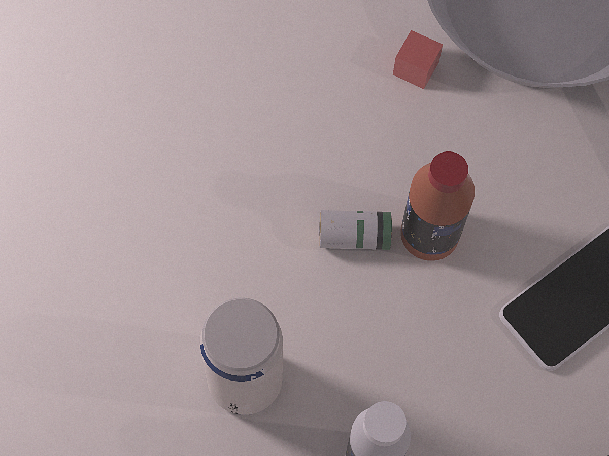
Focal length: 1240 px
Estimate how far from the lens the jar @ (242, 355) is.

917 millimeters

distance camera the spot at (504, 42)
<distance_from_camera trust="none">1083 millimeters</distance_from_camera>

1167 millimeters

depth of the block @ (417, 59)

1126 millimeters

